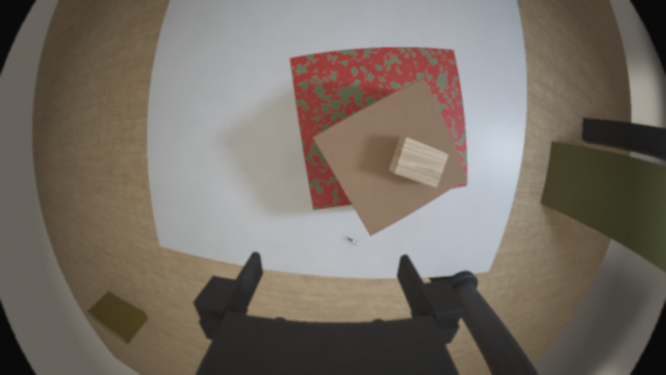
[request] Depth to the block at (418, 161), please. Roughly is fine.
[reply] 8 inches
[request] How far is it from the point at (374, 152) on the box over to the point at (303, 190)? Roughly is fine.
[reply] 6 inches
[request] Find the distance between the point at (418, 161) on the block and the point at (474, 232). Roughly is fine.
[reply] 10 inches
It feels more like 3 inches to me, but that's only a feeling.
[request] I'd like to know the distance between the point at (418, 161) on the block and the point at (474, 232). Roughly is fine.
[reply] 10 inches
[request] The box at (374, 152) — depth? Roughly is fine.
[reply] 9 inches
